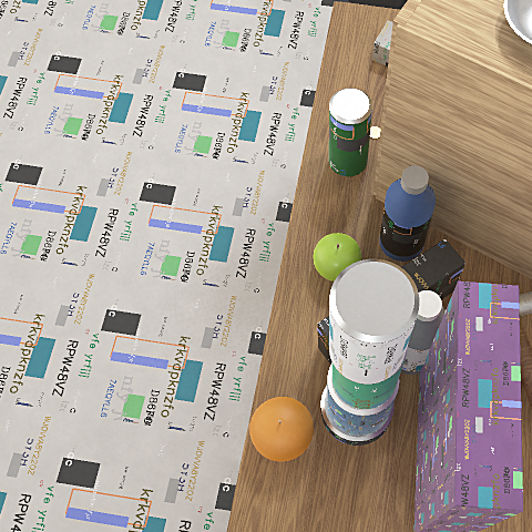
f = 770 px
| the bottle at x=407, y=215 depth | 88.5 cm. |
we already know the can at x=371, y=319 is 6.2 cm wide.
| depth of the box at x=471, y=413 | 61.4 cm. |
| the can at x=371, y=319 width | 6.2 cm. |
